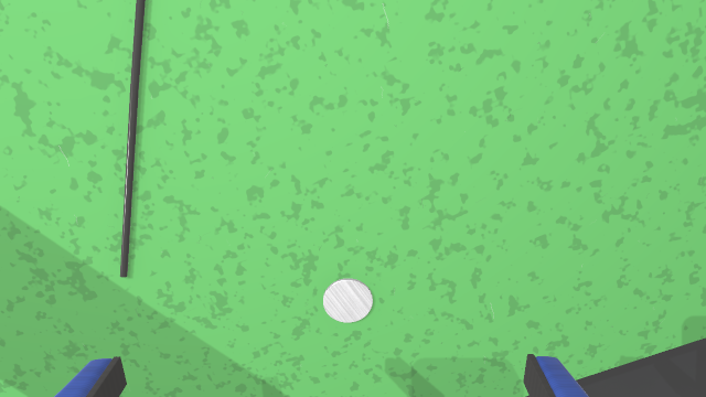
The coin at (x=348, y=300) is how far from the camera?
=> about 0.245m
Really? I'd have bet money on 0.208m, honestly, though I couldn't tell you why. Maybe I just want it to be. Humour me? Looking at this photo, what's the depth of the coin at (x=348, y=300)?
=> about 0.245m
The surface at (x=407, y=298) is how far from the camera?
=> about 0.248m
